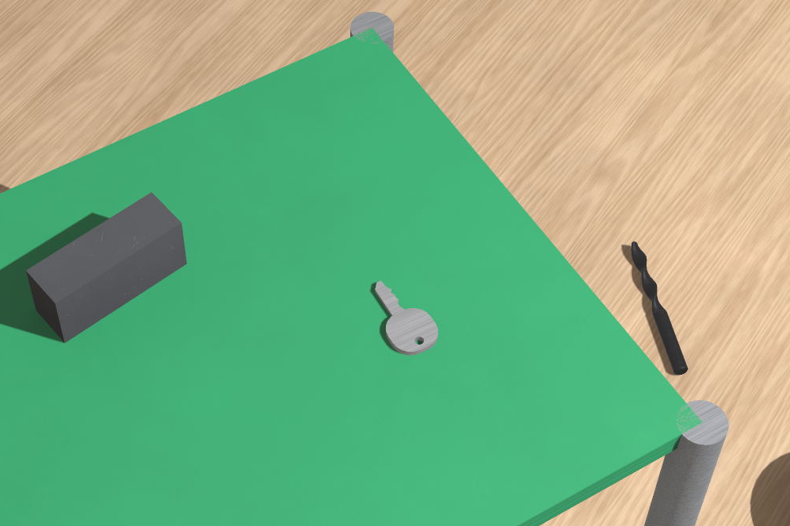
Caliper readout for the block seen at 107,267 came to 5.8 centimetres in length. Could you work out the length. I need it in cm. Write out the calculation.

Physical size = 5.8 cm (your figure)
There's nothing to calculate: the length is 5.8 cm.
